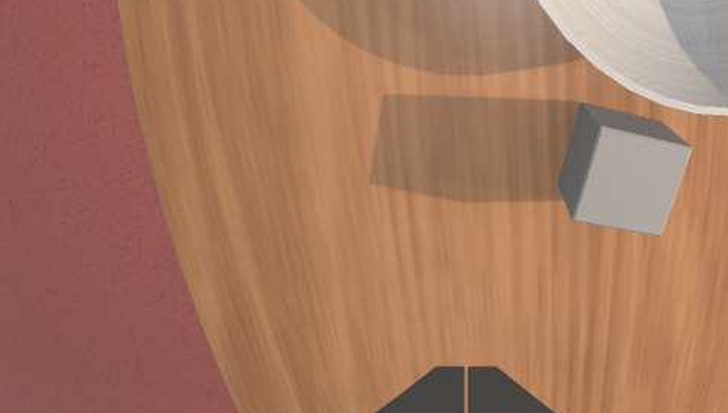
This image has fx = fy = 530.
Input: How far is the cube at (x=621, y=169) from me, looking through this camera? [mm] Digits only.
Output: 181
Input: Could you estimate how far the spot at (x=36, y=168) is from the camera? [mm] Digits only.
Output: 1454
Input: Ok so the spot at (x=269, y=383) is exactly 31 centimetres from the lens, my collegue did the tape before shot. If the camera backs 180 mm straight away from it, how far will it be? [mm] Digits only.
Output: 490
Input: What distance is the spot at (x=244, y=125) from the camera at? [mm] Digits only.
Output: 242
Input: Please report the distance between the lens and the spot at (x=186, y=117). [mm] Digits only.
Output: 246
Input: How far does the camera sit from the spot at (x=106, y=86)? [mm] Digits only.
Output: 1276
